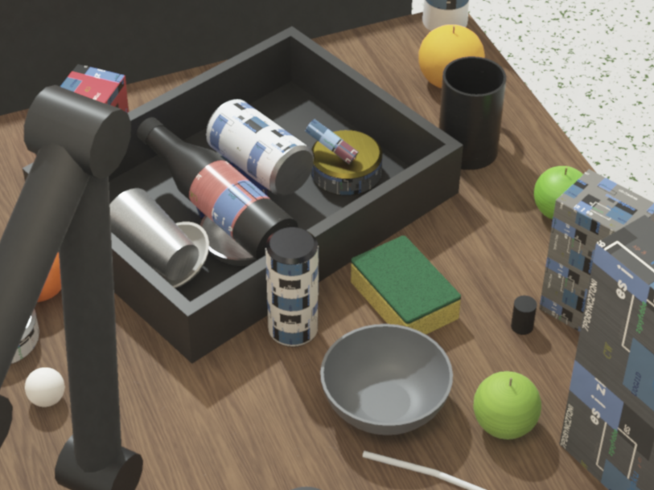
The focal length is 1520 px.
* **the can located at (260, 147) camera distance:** 1714 millimeters
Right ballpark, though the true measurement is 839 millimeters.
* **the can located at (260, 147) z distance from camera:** 839 millimeters
